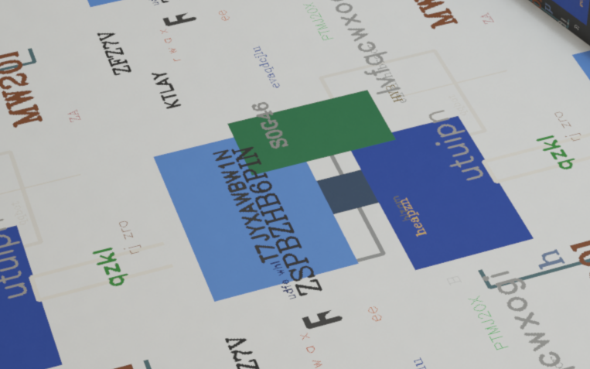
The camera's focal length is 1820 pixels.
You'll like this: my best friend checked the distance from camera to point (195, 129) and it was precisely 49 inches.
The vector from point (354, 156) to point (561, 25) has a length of 8.1 inches.
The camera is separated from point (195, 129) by 49 inches.
